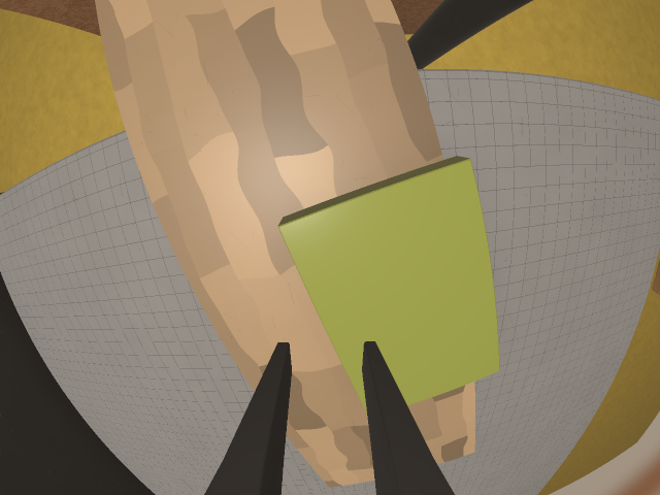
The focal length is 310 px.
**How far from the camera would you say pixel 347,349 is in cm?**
23.2

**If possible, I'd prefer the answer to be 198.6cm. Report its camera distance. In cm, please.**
23.2

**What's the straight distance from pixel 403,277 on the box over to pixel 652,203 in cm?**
33.7

